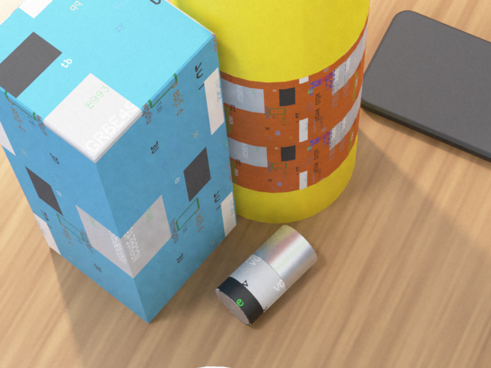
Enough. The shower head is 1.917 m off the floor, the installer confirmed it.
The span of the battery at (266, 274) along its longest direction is 0.054 m.
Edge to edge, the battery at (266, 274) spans 0.025 m.
